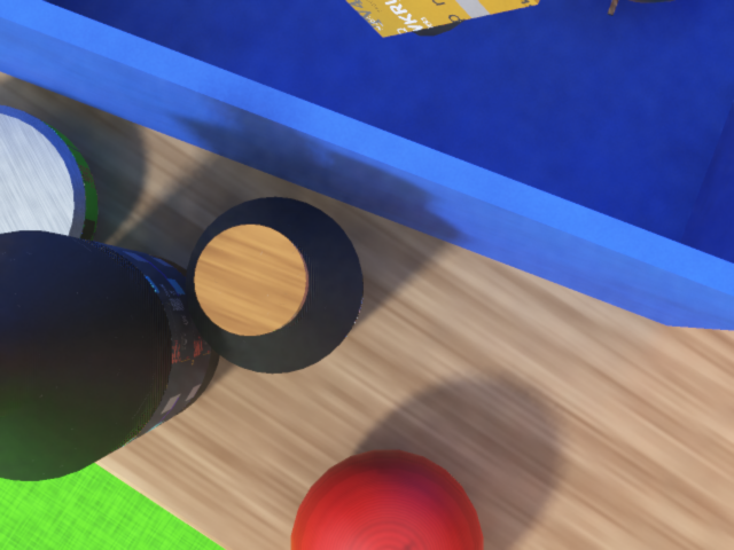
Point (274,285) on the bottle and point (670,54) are 29.7 centimeters apart.
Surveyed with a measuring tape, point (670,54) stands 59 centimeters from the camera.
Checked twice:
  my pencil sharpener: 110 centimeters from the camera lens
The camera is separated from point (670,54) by 59 centimeters.
